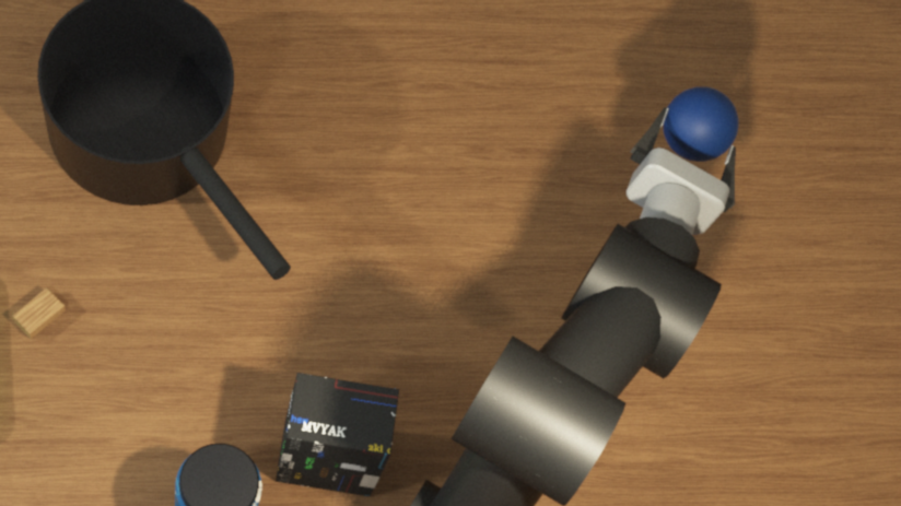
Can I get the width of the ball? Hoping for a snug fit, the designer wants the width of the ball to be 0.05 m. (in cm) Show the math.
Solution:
Distance from the camera ≈ 165.8 cm
Endpoints: (673, 151), (727, 97)
Size in the image = √((727 - 673)² + (151 - 97)²) = 76 px
Focal length ≈ 1720 px
True size = distance from the camera × size in the image / focal length = 165.8 × 76 / 1720 = 7.3 cm
